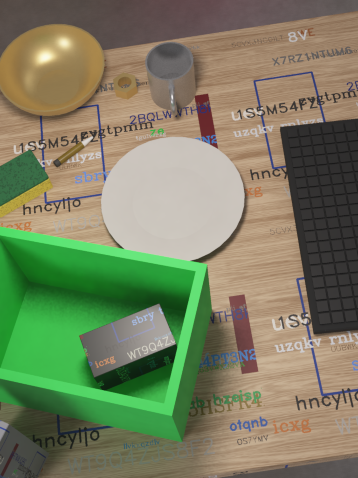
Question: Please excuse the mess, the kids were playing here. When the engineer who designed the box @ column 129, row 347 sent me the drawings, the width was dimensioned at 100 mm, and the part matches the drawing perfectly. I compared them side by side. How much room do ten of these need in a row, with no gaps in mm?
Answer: It works out to 1000 millimetres.

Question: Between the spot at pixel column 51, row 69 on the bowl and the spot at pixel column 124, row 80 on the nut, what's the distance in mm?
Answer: 116 millimetres

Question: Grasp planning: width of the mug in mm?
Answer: 64 millimetres wide.

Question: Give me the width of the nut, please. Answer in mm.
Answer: 32 millimetres wide.

